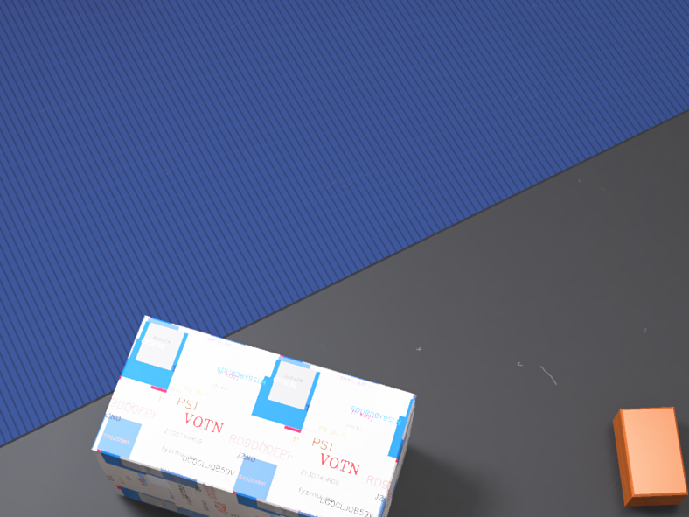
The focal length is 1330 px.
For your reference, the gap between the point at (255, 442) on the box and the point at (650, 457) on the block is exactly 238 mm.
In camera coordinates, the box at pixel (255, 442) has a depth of 712 mm.
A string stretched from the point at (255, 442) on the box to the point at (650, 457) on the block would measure 238 mm.
